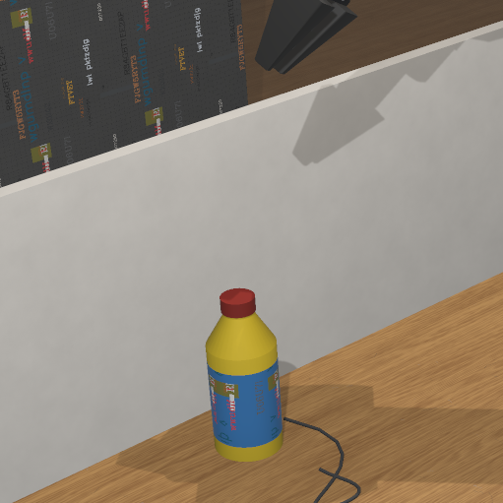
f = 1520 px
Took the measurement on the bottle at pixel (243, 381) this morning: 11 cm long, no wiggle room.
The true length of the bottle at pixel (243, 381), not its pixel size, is 11 cm.
